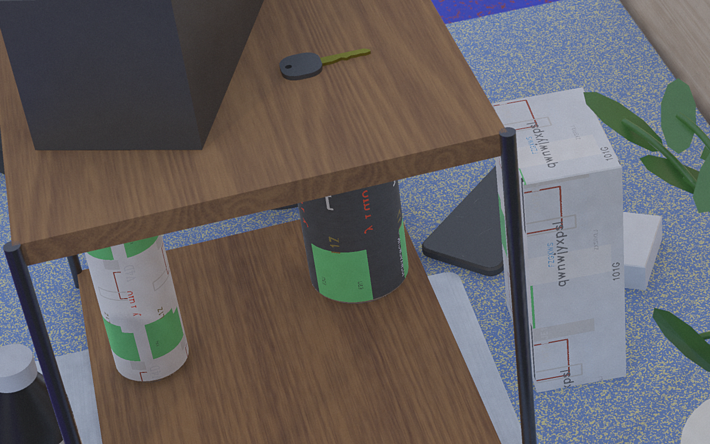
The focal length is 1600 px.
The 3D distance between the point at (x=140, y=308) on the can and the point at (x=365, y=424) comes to 17.2 cm.
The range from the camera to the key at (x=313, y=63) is 88.6 cm.
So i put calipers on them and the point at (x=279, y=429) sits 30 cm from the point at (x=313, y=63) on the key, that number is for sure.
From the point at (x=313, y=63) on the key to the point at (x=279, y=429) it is 30 cm.
